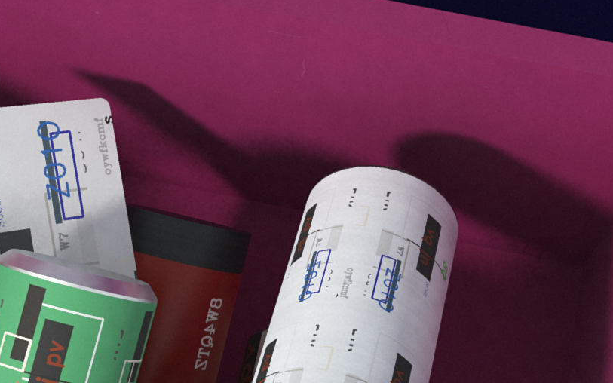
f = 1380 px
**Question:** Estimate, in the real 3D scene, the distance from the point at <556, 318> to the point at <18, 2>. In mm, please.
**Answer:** Roughly 256 mm

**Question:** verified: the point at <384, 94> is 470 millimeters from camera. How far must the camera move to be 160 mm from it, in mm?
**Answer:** 310 mm

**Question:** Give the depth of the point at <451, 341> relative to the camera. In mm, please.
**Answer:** Roughly 567 mm

